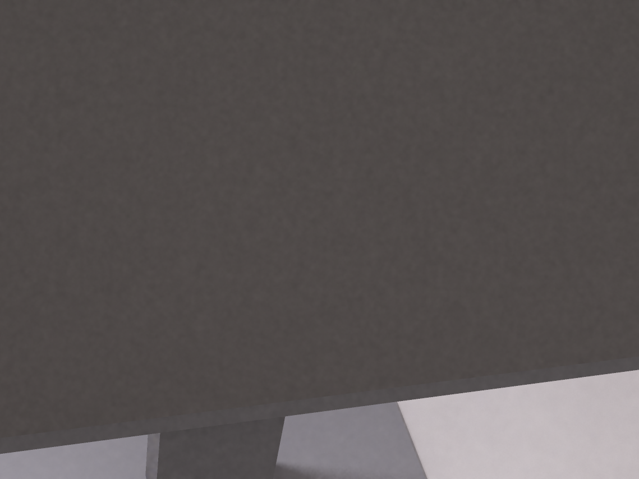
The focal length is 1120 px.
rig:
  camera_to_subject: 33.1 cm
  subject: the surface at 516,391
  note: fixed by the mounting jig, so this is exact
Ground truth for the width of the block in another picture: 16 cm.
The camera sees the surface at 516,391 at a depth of 33.1 cm.
